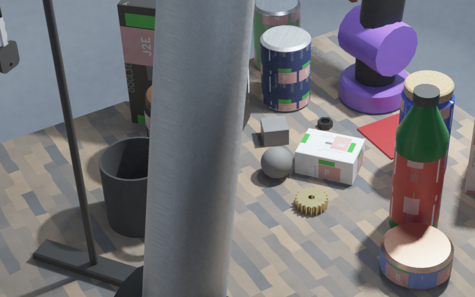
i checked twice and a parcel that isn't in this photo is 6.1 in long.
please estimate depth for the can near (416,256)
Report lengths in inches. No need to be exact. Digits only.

41

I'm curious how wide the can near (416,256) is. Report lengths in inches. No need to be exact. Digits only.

3

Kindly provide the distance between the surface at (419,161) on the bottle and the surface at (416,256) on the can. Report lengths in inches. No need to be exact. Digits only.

4

